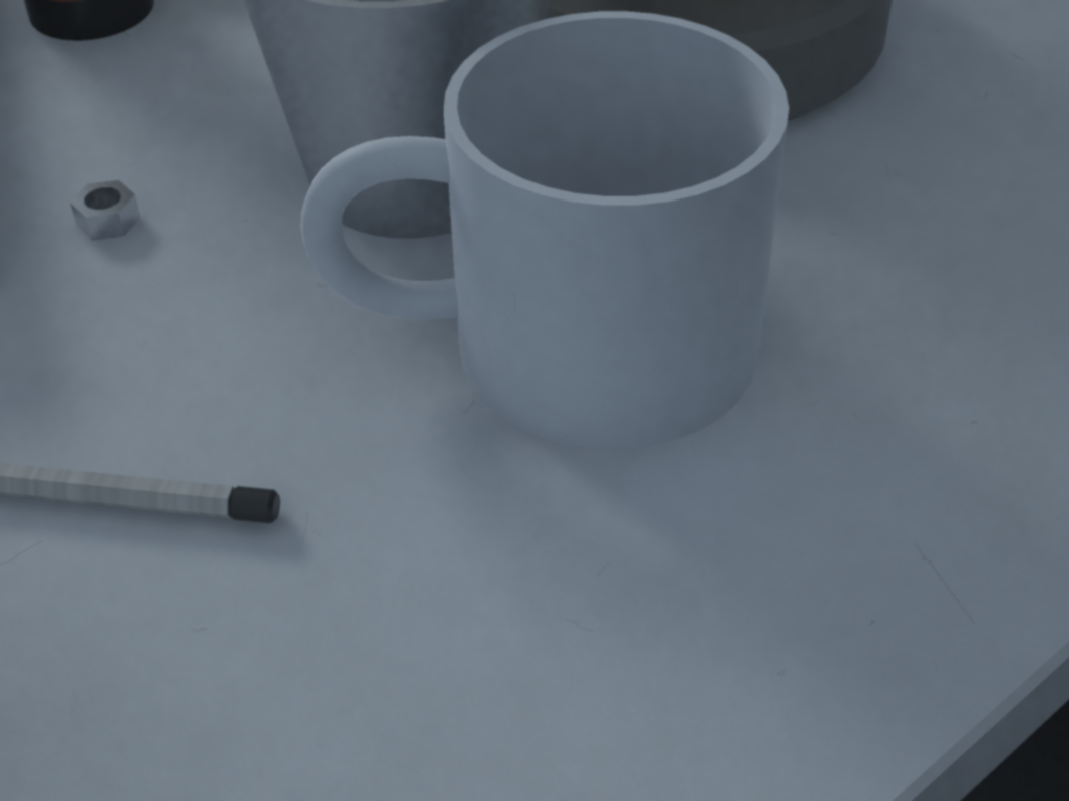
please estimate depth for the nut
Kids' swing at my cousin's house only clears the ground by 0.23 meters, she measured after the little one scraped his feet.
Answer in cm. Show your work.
Physical span ≈ 1.8 cm
Edge pixels: (74, 214), (137, 205)
Span in pixels = √((137 - 74)² + (214 - 205)²) = 64 px
Focal length ≈ 1510 px
Distance = focal length × physical span / span in pixels = 1510 × 1.8 / 64 = 42.5 cm
